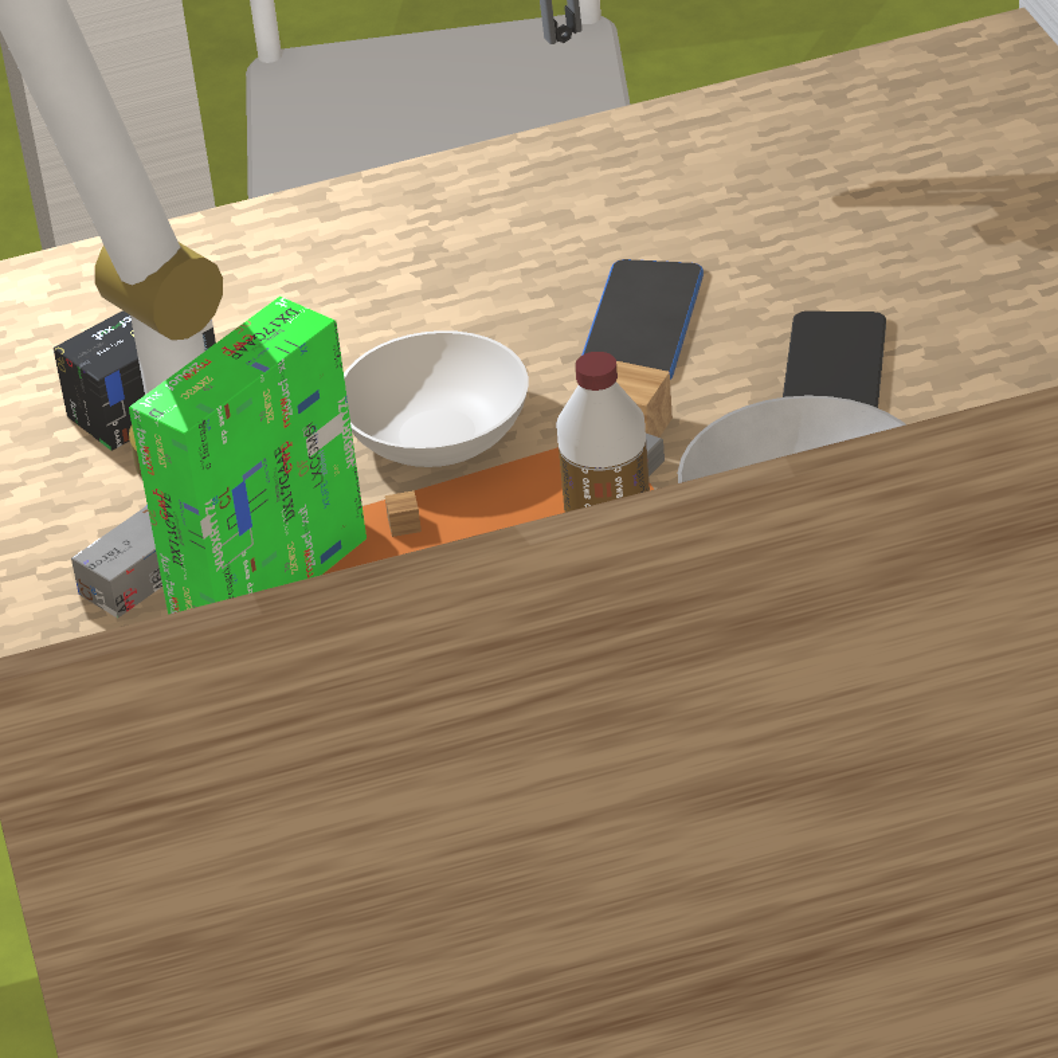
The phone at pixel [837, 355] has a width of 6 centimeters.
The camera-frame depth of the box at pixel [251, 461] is 205 centimeters.
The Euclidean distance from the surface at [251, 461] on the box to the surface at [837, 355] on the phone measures 44 centimeters.
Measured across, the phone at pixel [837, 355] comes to 6 centimeters.
